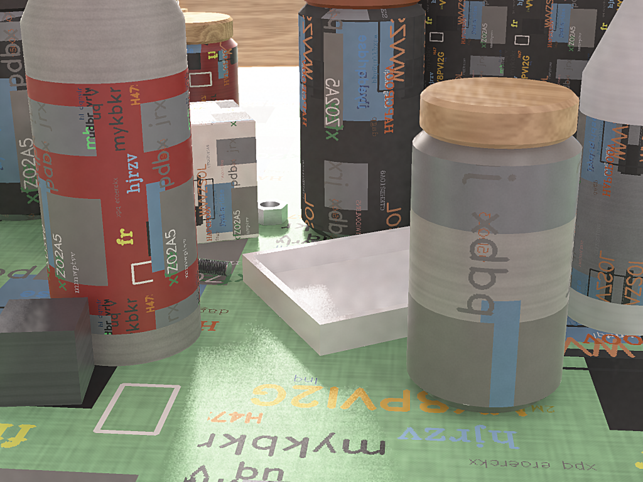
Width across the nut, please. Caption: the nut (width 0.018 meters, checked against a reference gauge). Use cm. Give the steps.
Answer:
Actual span = 1.8 cm (your figure)
No estimate is needed, so the answer is 1.8 cm.
